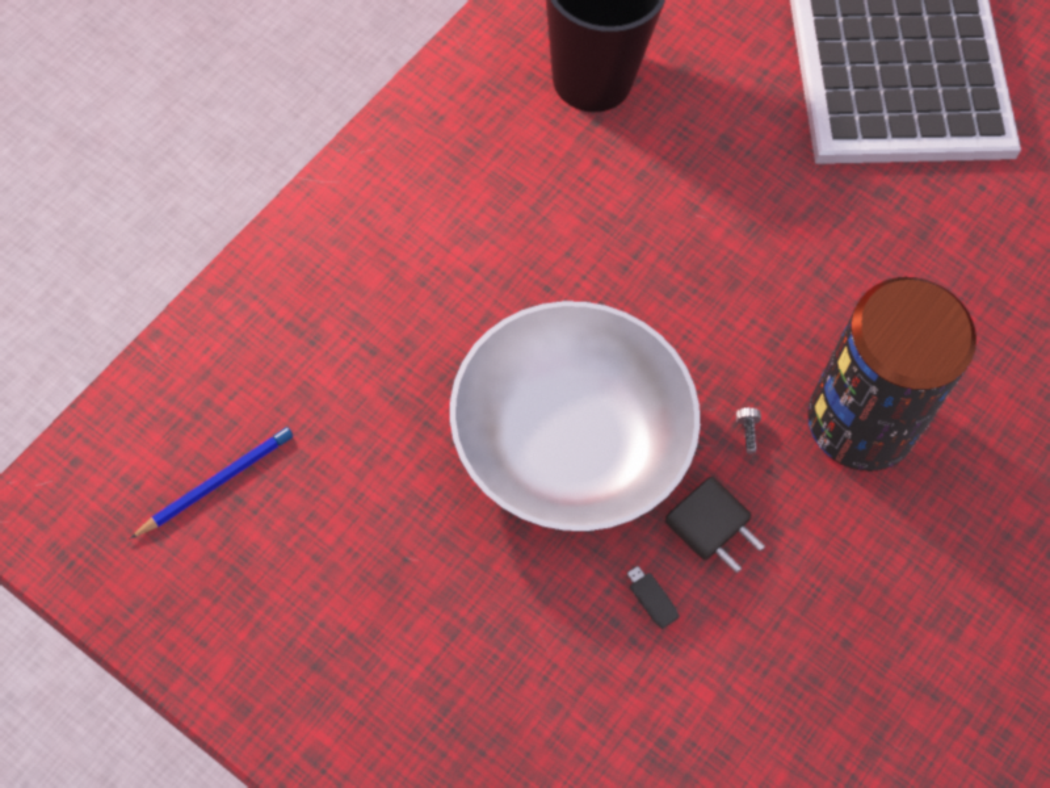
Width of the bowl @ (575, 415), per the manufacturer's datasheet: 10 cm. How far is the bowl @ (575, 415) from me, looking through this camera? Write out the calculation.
Actual size: about 10.0 cm, as given
Opposite edges: (450, 416), (698, 416)
Size in pixels = 698 - 450 = 248 px
Focal length: about 1640 px
Distance = focal length * actual size / size in pixels = 1640 * 10.0 / 248 = 66.1 cm
